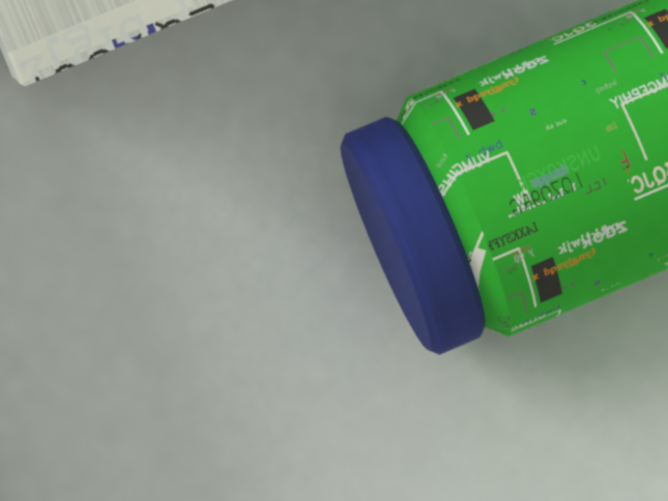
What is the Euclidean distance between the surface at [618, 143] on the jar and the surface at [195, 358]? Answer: 0.131 m
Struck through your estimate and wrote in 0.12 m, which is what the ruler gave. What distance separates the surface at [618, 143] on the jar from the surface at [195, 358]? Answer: 0.12 m
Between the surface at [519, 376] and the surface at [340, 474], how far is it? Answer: 0.049 m
